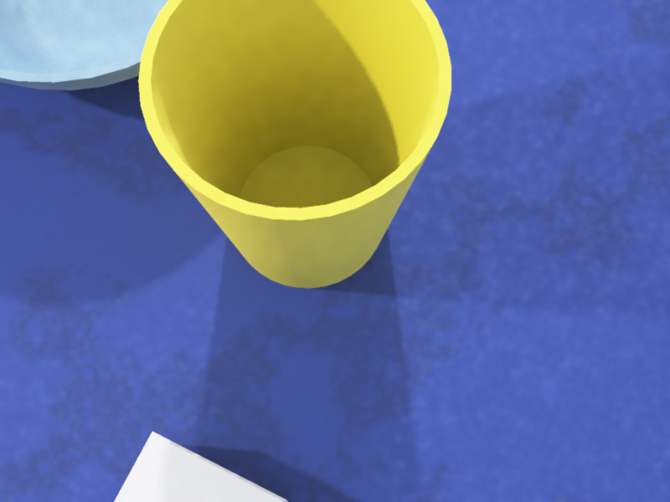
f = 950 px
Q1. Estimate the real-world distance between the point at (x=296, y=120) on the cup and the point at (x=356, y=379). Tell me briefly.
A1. Around 90 mm.

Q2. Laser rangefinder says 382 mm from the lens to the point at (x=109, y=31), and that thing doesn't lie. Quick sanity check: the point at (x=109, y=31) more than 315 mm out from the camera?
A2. yes

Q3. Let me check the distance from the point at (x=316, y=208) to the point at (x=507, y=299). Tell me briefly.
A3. 131 mm

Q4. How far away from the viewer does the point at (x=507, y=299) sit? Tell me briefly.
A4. Depth: 352 mm.

